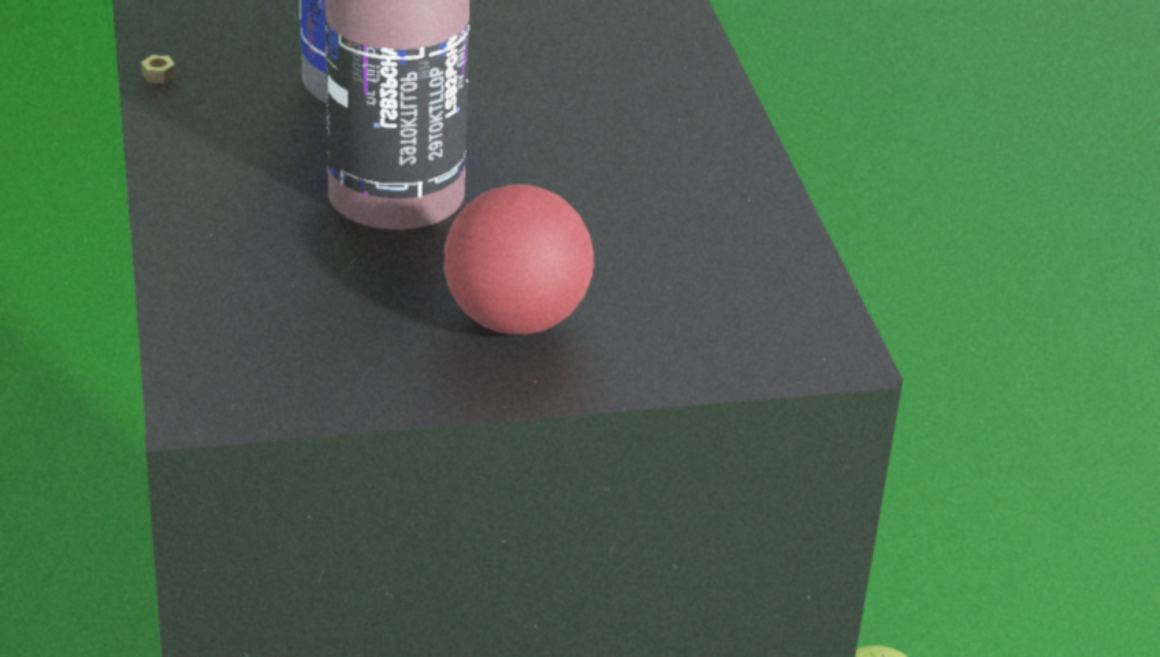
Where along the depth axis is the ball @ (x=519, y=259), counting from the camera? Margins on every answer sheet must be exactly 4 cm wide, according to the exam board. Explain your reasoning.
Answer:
Physical size ~ 5.5 cm
Edge pixels: (445, 259), (592, 259)
Apparent size = 592 - 445 = 147 px
Focal length ~ 2260 px
Distance from the camera = focal length * physical size / apparent size = 2260 * 5.5 / 147 = 84.6 cm
